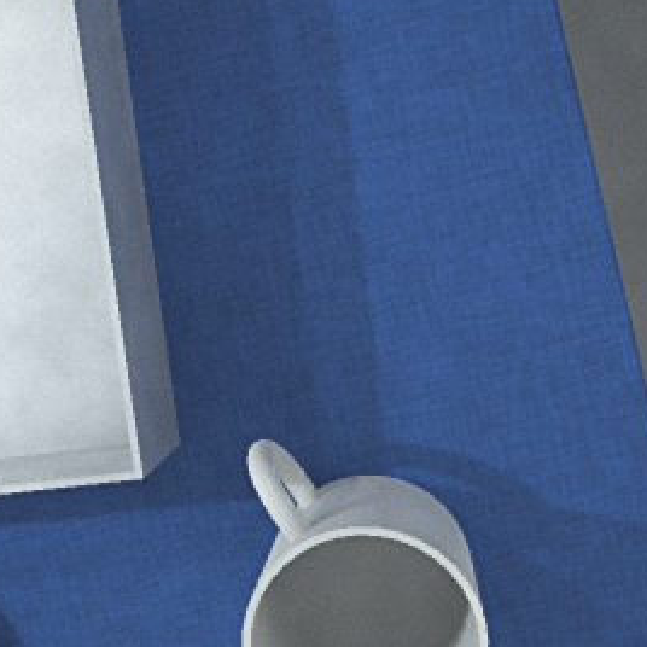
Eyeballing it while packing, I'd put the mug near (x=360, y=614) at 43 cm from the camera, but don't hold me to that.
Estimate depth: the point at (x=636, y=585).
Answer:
Approx. 53.2 cm.
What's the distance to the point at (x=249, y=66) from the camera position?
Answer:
Approx. 52.7 cm.
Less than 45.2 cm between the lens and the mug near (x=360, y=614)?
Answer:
Nope.
